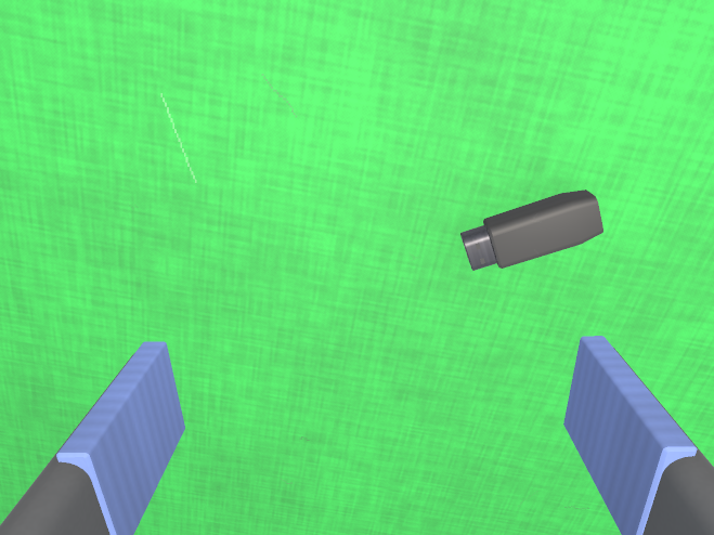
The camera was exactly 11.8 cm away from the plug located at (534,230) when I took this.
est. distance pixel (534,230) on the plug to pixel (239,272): 8.3 cm.
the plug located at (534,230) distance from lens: 11.8 cm.
